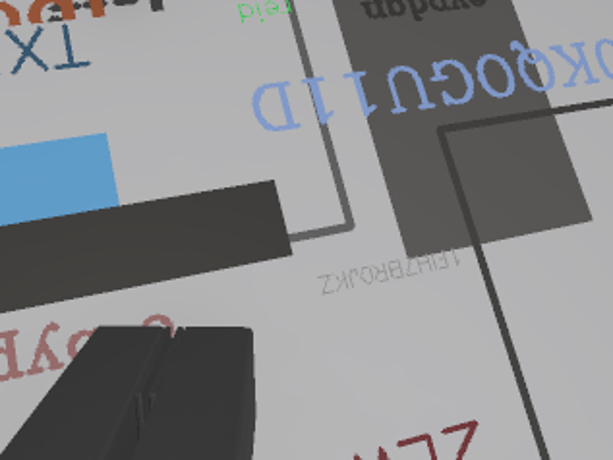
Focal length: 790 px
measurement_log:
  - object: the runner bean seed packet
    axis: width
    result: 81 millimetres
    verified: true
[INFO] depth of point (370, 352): 127 millimetres
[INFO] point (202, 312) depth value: 125 millimetres
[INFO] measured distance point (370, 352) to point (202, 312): 27 millimetres
